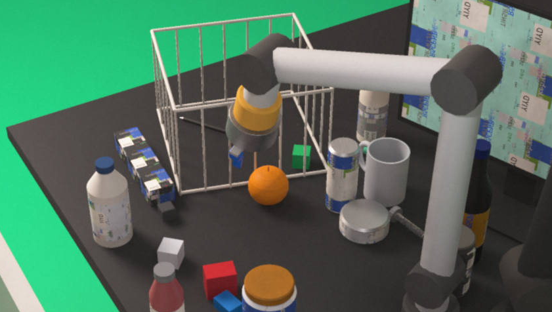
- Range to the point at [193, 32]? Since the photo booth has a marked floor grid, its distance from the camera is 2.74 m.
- 2.74 m
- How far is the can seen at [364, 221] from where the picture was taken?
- 1.22 m
